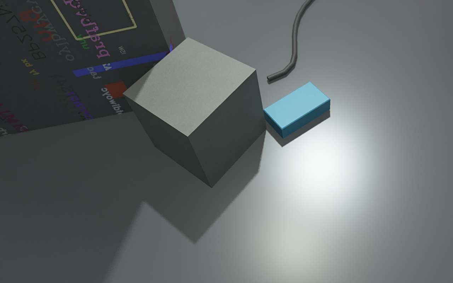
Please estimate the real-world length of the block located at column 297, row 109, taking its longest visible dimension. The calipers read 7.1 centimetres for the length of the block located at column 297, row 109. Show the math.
Actual size = 7.1 cm (given)
There's nothing to calculate: the length is 7.1 cm.
